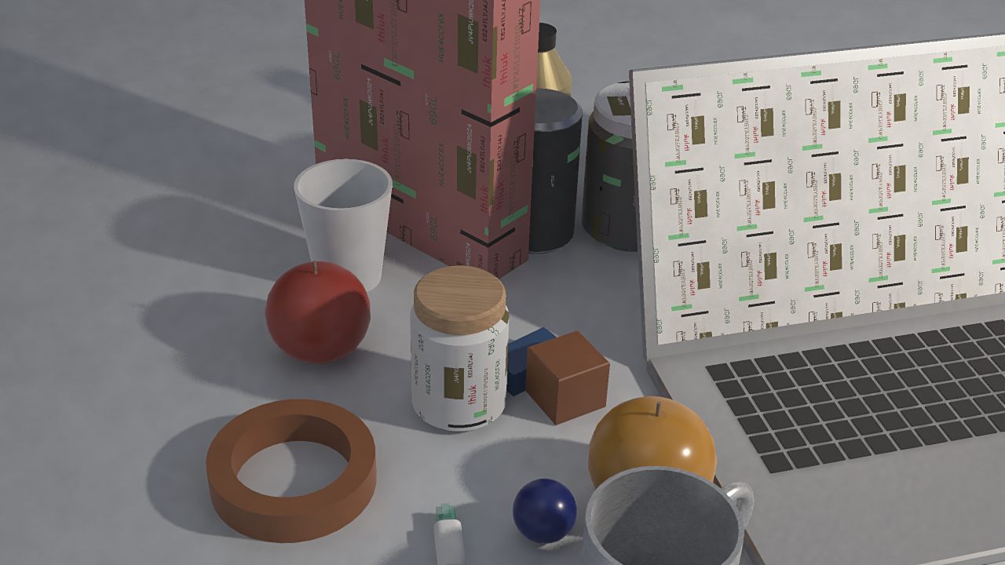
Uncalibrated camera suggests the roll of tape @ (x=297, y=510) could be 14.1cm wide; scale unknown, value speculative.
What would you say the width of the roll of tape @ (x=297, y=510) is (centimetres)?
About 10.5cm.

